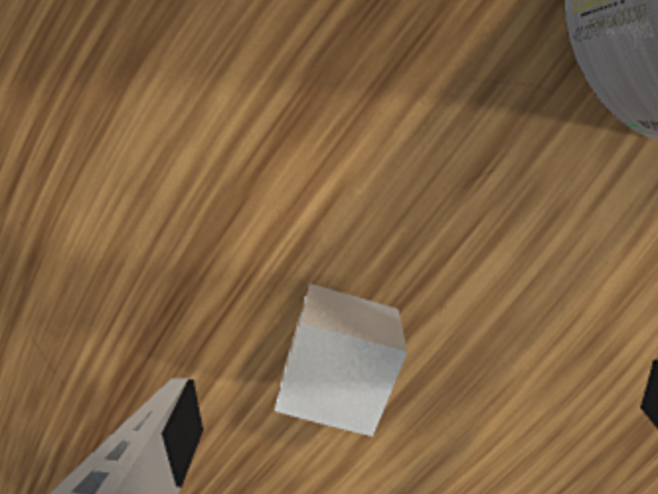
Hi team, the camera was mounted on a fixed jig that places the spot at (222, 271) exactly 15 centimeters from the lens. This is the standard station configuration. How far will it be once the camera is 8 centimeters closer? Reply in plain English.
That comes to 7 centimeters.

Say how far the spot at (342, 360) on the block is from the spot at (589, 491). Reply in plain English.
The 3D distance between the spot at (342, 360) on the block and the spot at (589, 491) comes to 13.1 centimeters.

